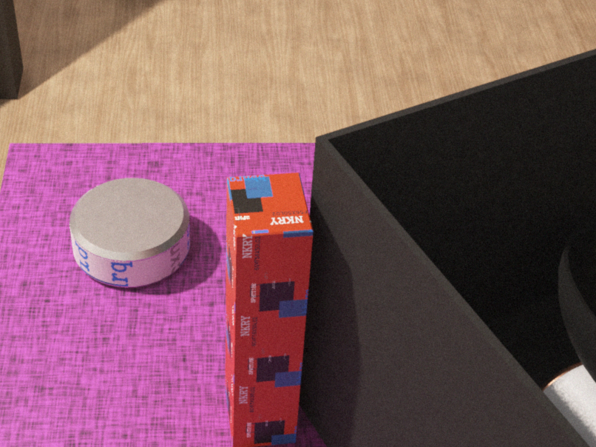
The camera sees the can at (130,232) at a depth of 0.772 meters.
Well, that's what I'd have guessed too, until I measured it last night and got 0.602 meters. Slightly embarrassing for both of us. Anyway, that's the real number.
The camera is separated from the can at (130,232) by 0.602 meters.
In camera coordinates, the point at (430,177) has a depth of 0.492 meters.
